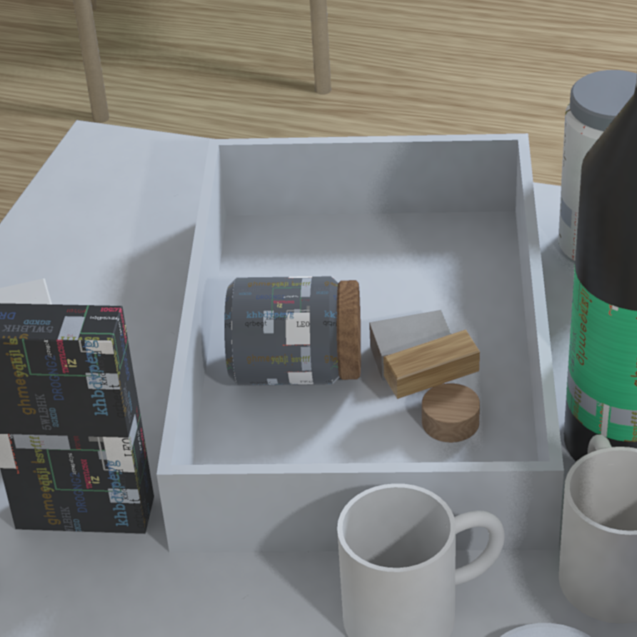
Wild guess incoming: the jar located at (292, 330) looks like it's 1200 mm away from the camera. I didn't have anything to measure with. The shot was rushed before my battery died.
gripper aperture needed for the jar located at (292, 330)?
97 mm.

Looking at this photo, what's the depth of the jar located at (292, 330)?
1155 mm.

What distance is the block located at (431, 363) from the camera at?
1157 mm.

